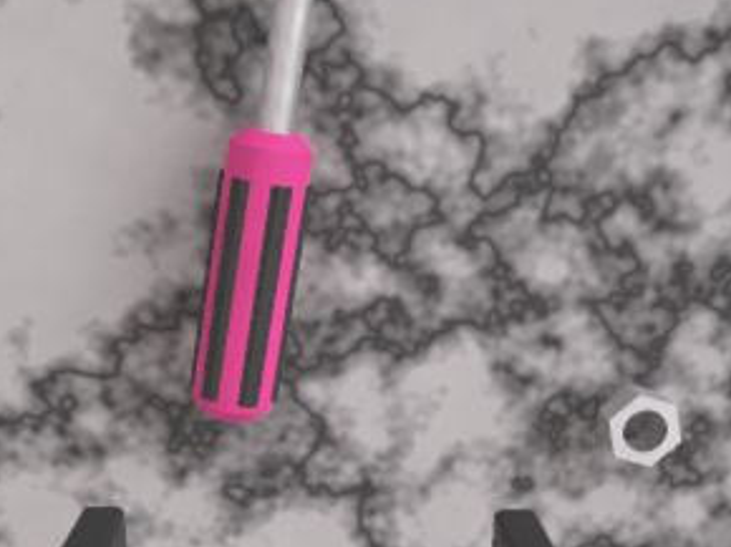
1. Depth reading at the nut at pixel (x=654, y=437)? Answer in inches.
about 10.5 inches
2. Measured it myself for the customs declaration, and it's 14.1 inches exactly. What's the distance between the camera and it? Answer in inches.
14.1 inches
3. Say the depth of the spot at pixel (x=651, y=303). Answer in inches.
about 13.9 inches
